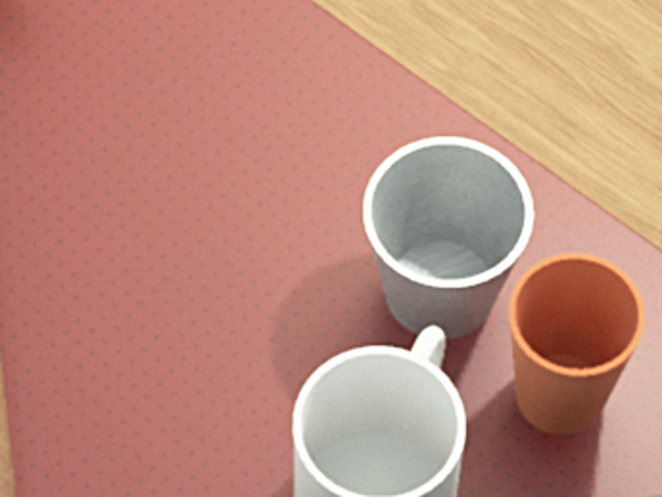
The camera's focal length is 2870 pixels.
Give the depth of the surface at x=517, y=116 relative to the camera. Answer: Around 2.59 m
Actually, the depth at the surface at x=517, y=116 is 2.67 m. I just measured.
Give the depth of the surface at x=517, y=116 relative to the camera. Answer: 2.67 m
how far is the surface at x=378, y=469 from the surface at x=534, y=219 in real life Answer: Around 0.19 m
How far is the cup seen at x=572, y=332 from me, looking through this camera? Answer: Around 1.63 m
